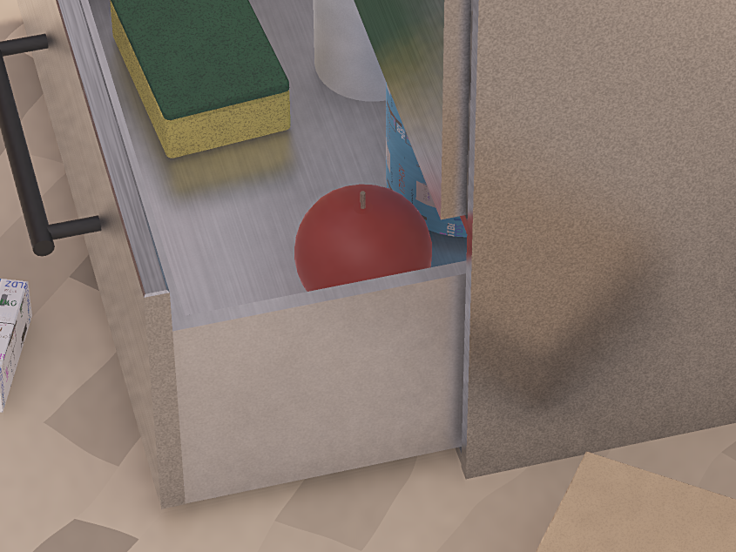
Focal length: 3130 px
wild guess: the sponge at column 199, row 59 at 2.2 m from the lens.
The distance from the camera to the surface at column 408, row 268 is 1.57 m.
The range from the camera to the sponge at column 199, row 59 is 1.69 m.
